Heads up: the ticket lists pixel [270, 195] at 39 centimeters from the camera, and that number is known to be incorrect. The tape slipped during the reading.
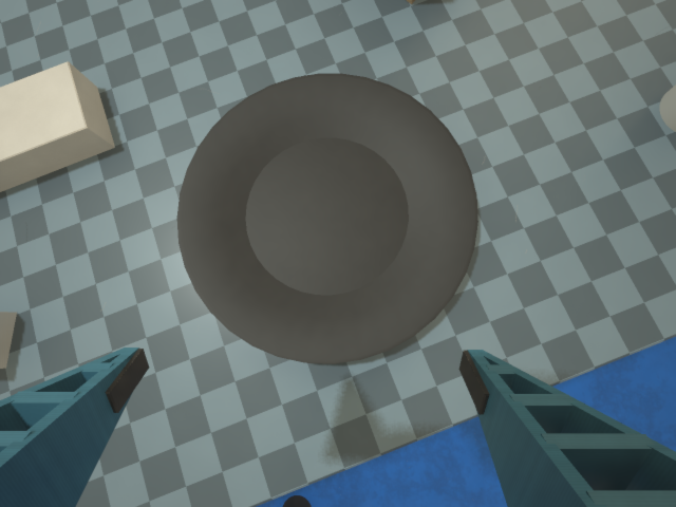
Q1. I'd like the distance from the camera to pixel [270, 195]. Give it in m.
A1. Estimated at 0.286 meters.

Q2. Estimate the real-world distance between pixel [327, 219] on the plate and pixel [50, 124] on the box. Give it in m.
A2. About 0.241 meters, straight-line.

